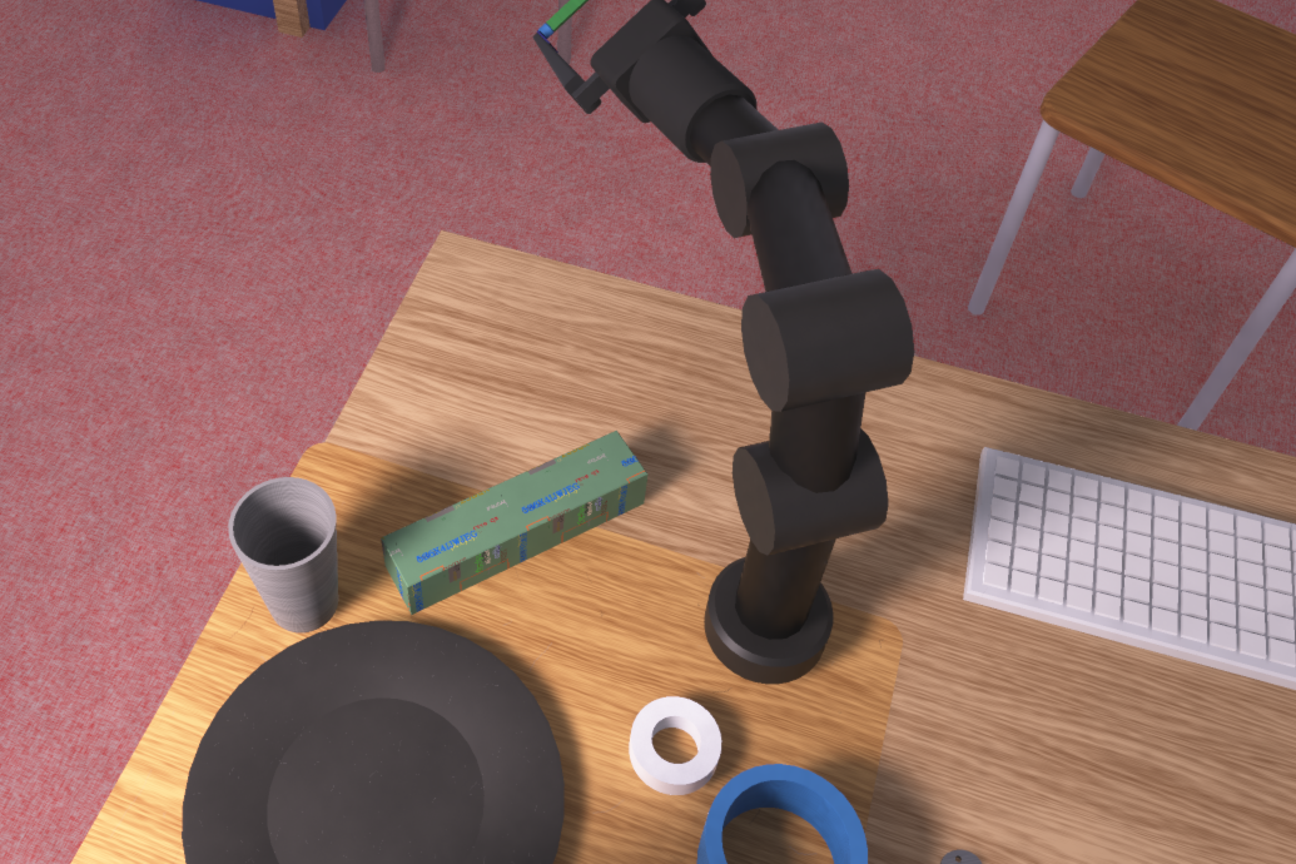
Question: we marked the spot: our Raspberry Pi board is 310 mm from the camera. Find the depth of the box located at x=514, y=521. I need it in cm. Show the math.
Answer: True size ≈ 5.6 cm
Edges: (499, 484), (533, 555)
Size in the image = √((533 − 499)² + (555 − 484)²) = 79 px
Focal length ≈ 1310 px
Depth = focal length × true size ÷ size in the image = 1310 × 5.6 ÷ 79 = 92.9 cm
